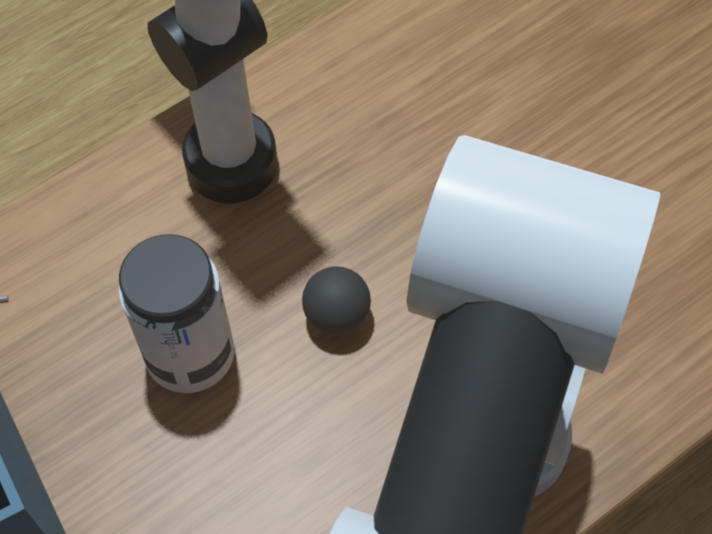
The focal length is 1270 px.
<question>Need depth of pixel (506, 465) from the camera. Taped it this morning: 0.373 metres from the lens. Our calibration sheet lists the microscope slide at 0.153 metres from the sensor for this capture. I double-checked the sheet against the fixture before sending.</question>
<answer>0.373 metres</answer>
